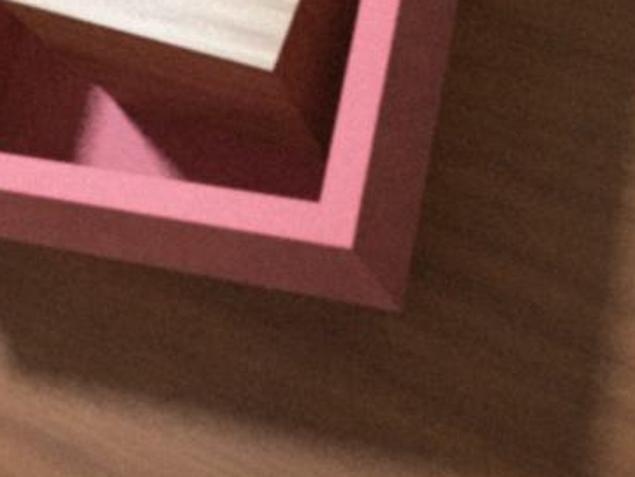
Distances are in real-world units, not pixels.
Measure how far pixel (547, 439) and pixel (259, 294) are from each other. approx 61 mm
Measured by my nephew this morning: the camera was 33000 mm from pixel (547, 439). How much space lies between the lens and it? It looks closer to 175 mm, so I'd double-check that 33000 mm.
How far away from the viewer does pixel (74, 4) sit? I'd say 149 mm.
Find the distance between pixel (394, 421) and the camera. It's 181 mm away.
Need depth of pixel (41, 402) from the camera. Roughly 194 mm from the viewpoint.
